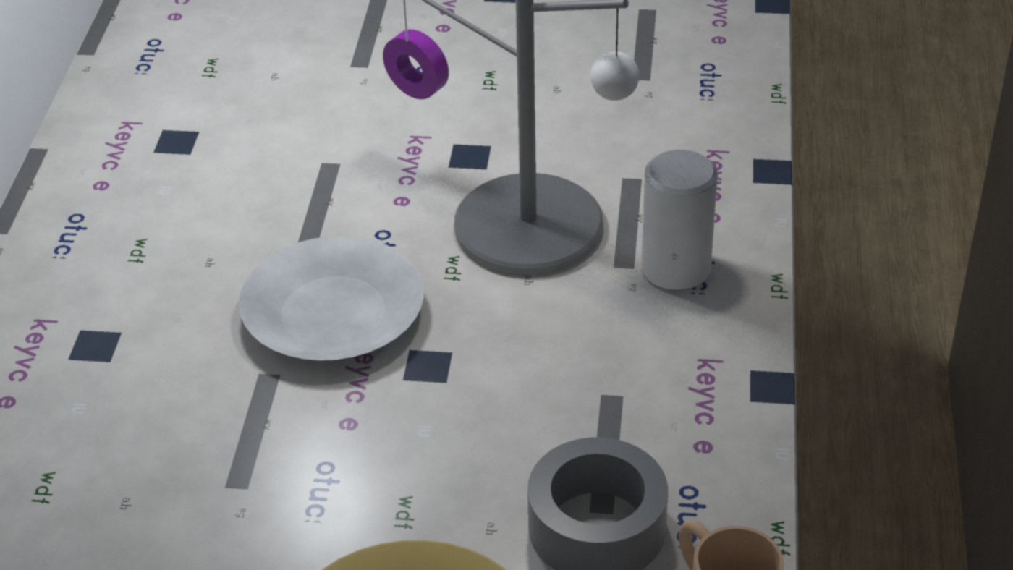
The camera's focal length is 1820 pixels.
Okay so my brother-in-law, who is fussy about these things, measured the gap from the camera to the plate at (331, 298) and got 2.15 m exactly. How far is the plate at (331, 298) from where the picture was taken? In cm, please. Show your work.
Depth = 215.0 cm, as given
No estimate is needed, so the answer is 215.0 cm.
